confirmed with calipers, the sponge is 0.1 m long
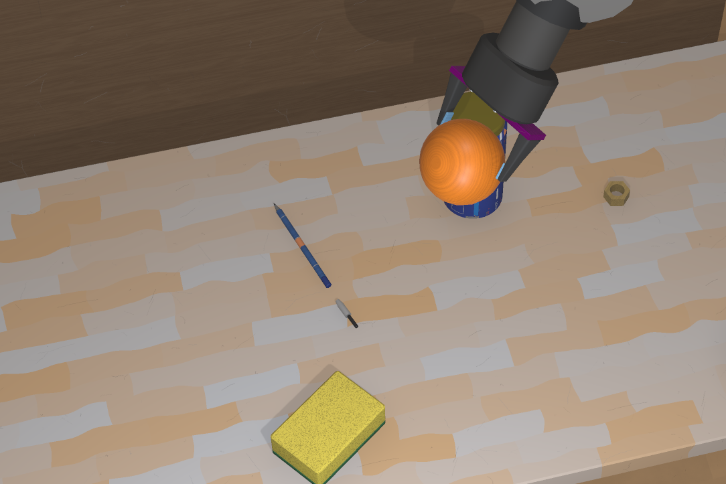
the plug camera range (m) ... 1.8
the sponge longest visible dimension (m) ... 0.1
